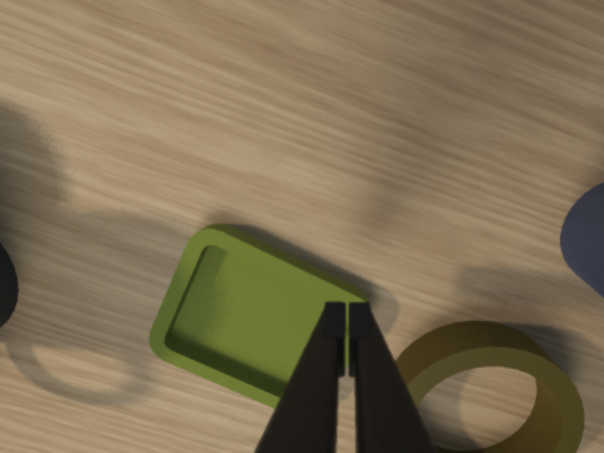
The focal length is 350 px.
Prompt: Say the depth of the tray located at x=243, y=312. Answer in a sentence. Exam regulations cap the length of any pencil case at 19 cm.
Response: The range from the camera to the tray located at x=243, y=312 is 18.7 cm.

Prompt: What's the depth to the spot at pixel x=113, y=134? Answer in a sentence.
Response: The depth of the spot at pixel x=113, y=134 is 17.4 cm.

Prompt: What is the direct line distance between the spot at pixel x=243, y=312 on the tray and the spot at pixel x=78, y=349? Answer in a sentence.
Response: The 3D distance between the spot at pixel x=243, y=312 on the tray and the spot at pixel x=78, y=349 comes to 9.9 cm.

